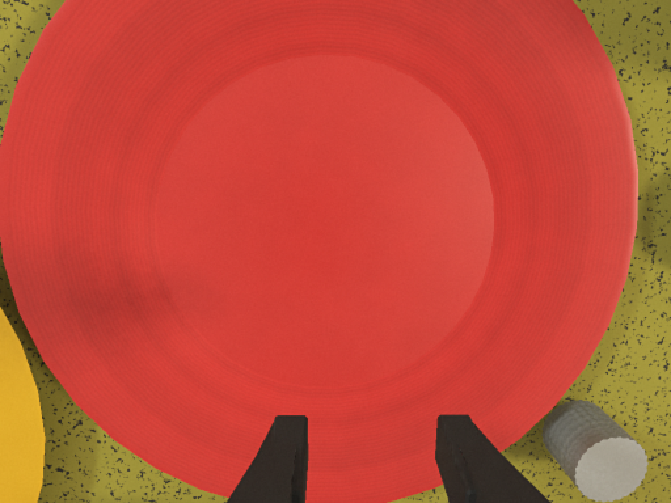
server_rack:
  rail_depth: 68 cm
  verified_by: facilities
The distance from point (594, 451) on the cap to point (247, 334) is 15.3 cm.
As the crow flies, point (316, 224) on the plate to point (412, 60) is 7.2 cm.
